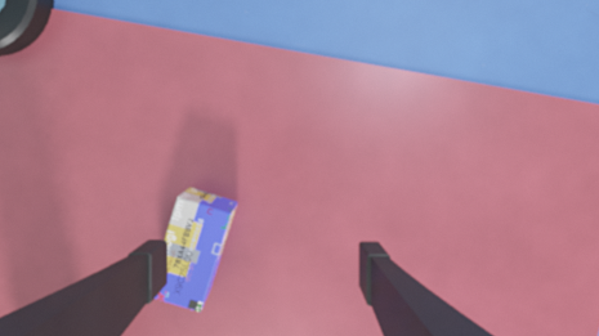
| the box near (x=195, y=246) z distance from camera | 25.7 cm |
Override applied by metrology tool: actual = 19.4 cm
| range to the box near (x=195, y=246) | 19.4 cm |
